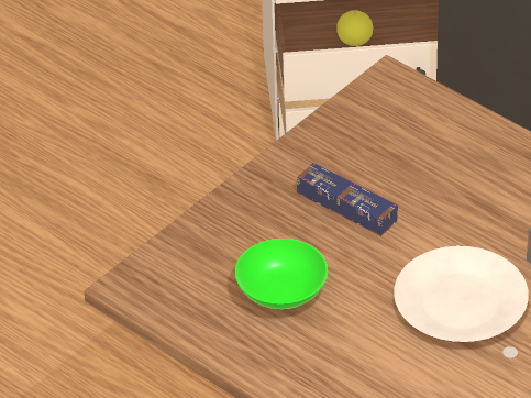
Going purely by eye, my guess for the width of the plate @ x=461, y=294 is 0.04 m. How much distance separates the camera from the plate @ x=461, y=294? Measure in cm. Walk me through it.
Actual span: about 22.4 cm
Opposite edges: (394, 294), (528, 294)
Span in pixels = 528 - 394 = 134 px
Focal length: about 2500 px
Depth = focal length * actual span / span in pixels = 2500 * 22.4 / 134 = 417.9 cm
